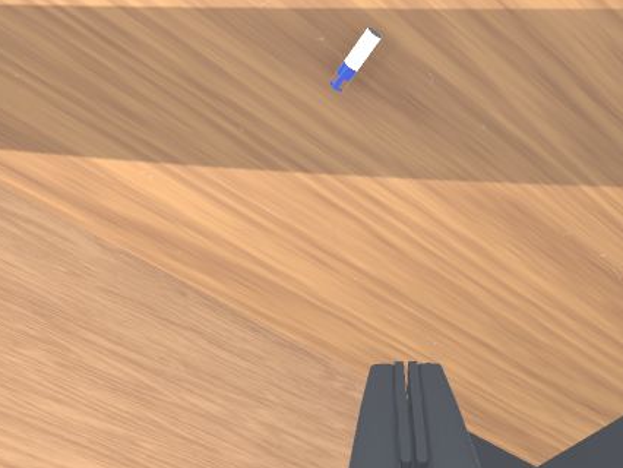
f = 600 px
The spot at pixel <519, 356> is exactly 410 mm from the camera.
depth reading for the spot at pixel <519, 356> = 410 mm
